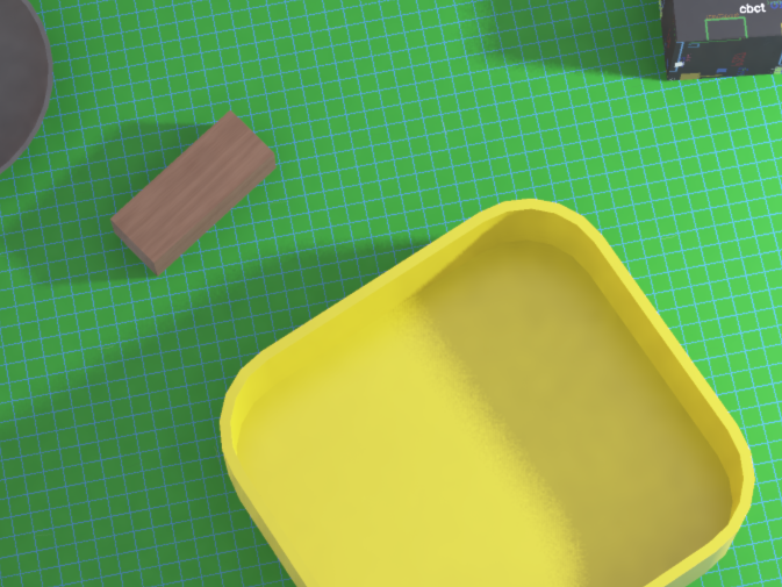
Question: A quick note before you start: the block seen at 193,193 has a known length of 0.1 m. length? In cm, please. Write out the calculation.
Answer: Physical size ≈ 10.0 cm, as given
There's nothing to calculate: the length is 10.0 cm.
